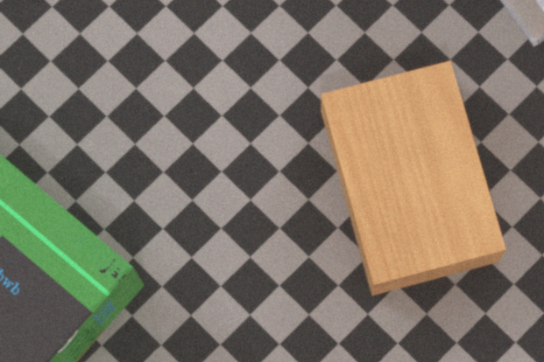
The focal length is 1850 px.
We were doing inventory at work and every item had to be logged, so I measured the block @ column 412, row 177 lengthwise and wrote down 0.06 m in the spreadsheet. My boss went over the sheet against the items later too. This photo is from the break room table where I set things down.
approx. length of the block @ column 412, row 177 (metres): 0.06
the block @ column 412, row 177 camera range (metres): 0.53
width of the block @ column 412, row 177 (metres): 0.04
